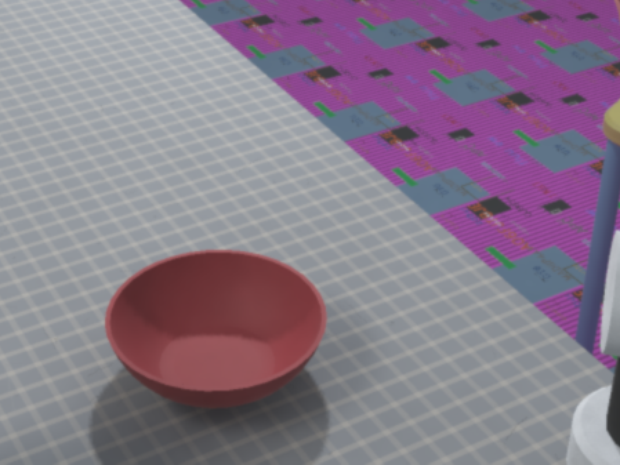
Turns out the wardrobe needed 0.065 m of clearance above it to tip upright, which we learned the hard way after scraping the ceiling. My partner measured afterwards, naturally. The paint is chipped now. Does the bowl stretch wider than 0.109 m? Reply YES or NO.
YES
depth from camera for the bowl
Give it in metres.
0.82
